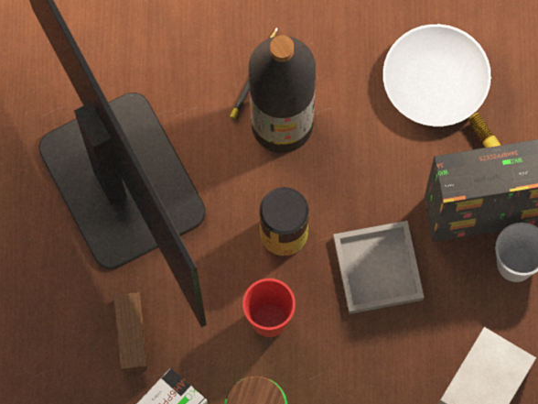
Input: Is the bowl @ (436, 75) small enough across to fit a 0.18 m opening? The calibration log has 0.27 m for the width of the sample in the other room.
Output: yes
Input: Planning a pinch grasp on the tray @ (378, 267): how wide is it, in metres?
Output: roughly 0.11 m
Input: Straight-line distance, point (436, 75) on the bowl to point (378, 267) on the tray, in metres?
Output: roughly 0.29 m
